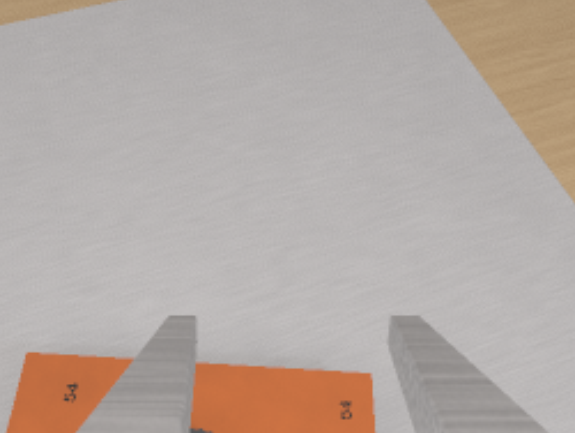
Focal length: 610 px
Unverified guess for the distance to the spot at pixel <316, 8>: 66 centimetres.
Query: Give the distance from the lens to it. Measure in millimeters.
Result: The spot at pixel <316, 8> sits about 635 mm away.
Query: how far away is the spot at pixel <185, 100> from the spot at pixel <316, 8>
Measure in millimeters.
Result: Close to 183 mm.
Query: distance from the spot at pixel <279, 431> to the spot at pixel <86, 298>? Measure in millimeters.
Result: Estimated: 176 mm.
